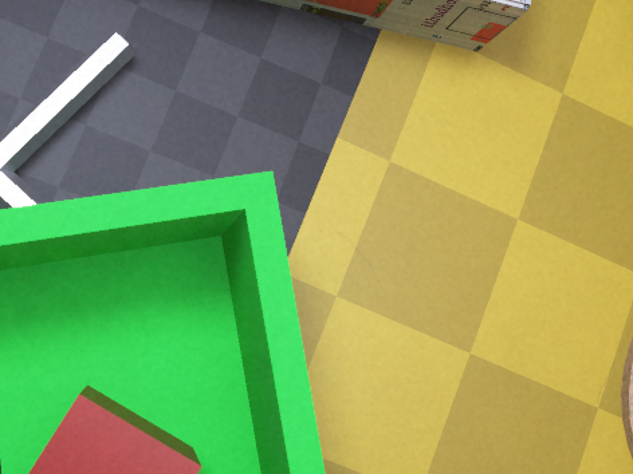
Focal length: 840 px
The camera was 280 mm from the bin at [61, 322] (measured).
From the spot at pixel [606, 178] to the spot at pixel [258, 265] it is 169 mm.
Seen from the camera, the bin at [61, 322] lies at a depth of 280 mm.
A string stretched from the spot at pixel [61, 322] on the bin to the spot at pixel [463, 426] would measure 147 mm.
